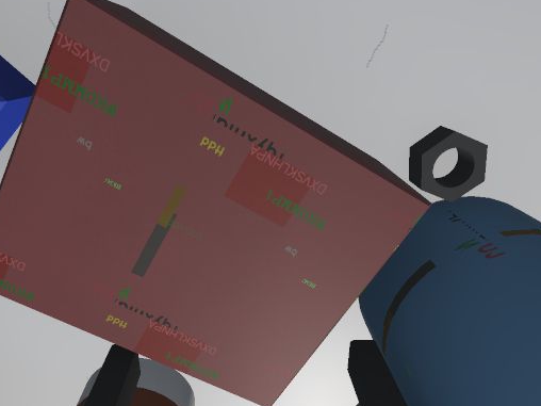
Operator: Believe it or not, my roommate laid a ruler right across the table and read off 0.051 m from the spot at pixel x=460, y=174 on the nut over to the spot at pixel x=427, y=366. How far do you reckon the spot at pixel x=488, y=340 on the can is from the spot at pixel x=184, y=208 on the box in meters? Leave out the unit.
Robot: 0.055
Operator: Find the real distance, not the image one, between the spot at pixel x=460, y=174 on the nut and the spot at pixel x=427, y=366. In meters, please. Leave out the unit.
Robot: 0.051
